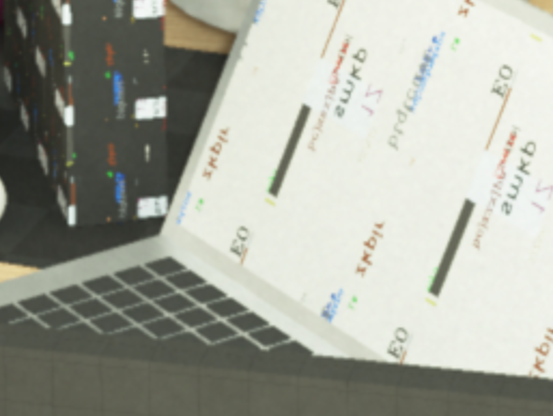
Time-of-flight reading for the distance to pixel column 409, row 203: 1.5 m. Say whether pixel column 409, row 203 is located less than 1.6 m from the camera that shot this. yes
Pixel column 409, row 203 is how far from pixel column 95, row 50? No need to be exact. 0.2 m
